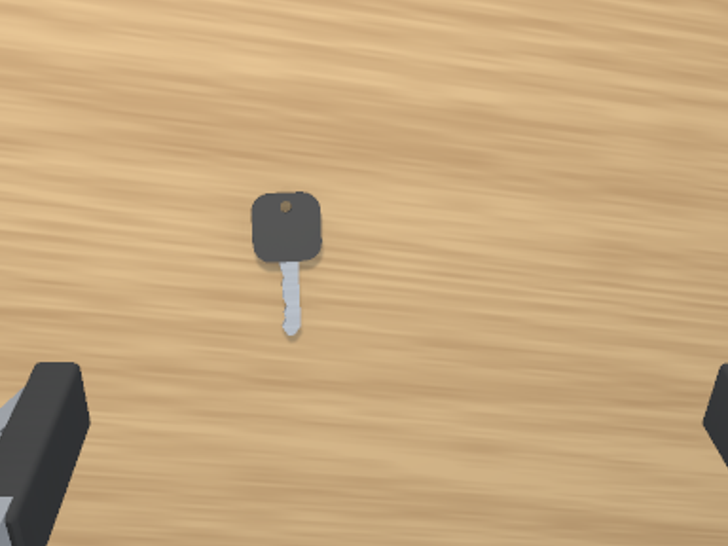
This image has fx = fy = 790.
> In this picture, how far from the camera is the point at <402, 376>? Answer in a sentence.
The distance between the lens and the point at <402, 376> is 28.6 centimeters.
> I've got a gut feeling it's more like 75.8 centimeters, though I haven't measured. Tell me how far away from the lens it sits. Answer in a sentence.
The distance between the lens and the point at <402, 376> is 28.6 centimeters.
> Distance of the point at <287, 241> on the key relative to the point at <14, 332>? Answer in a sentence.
A straight line from the point at <287, 241> on the key to the point at <14, 332> would be 9.6 centimeters long.
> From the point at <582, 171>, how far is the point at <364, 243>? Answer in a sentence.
Taking depth into account, the point at <582, 171> and the point at <364, 243> are 8.3 centimeters apart.
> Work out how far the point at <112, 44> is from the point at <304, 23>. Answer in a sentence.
The vector from the point at <112, 44> to the point at <304, 23> has a length of 6.3 centimeters.
